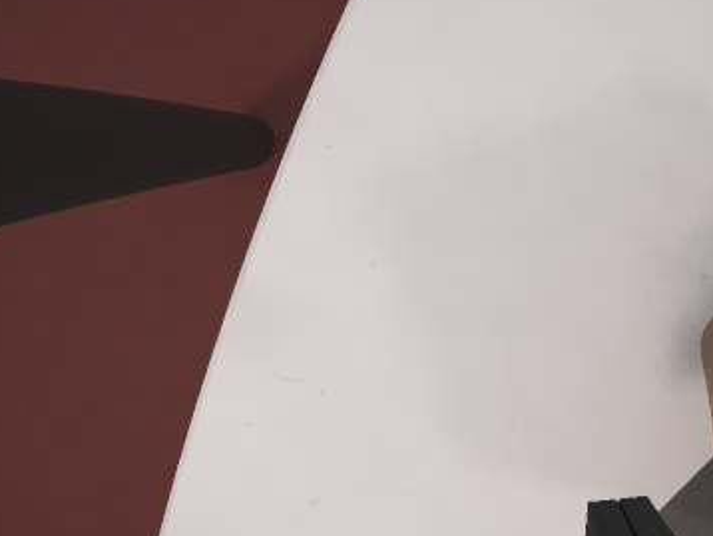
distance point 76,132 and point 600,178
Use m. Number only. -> 0.331
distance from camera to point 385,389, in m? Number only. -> 0.182
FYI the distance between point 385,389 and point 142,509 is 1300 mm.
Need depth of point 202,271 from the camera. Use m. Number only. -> 1.193
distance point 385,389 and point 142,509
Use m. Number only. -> 1.3
